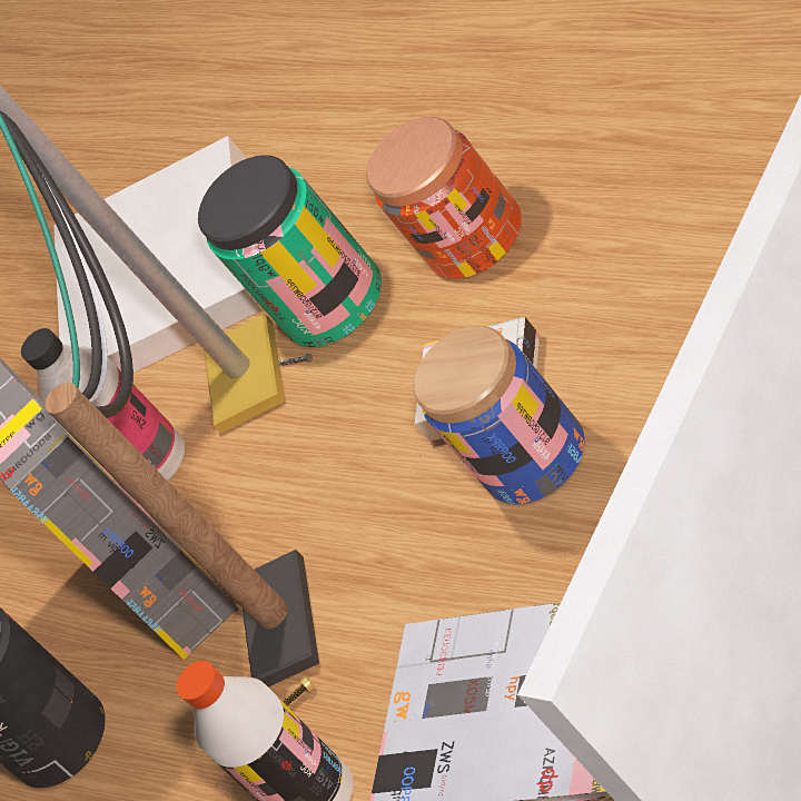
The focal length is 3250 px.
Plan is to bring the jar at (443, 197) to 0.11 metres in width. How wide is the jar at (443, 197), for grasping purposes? 0.08 metres
